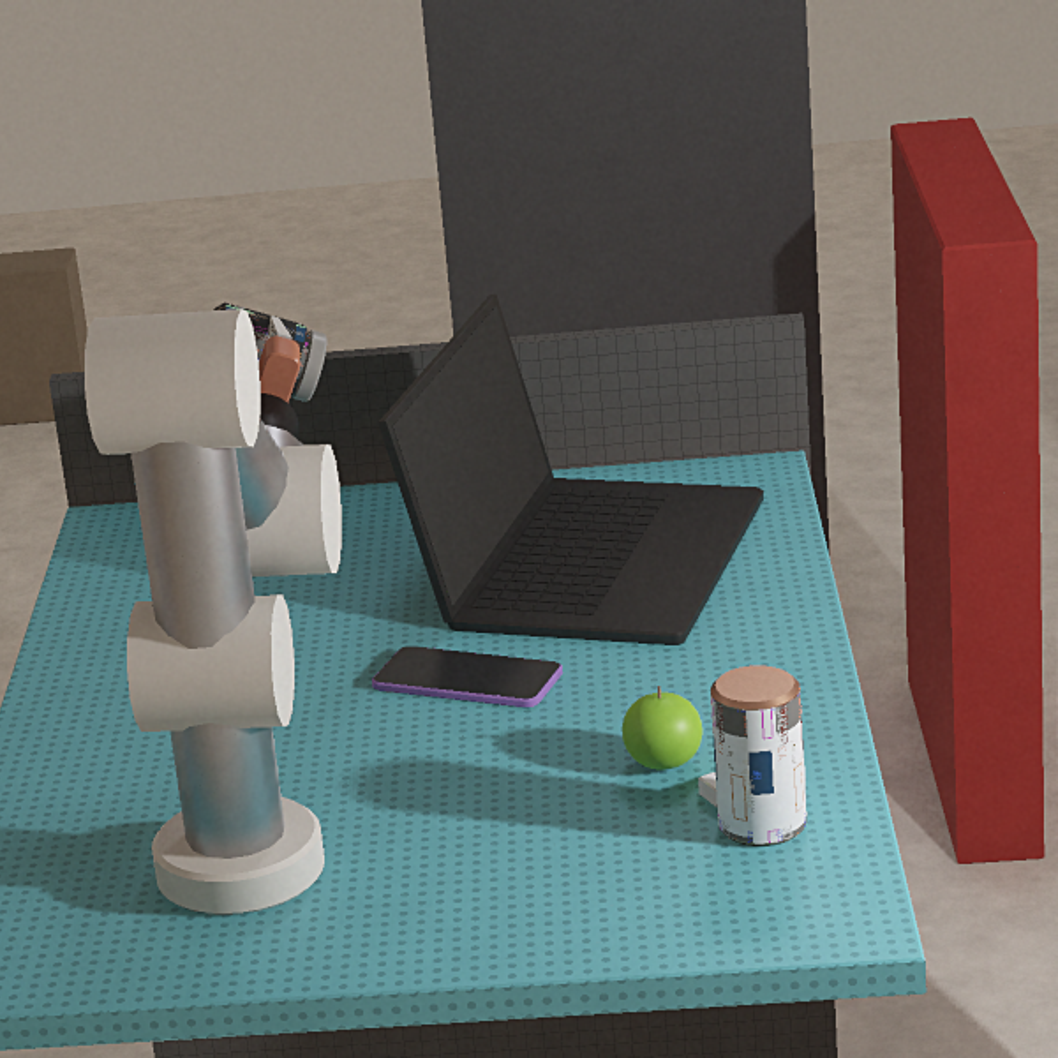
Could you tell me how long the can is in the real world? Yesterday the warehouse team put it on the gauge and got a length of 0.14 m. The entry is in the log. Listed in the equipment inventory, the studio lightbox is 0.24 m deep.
0.14 m
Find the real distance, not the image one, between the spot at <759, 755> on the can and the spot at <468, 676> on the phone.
~0.4 m
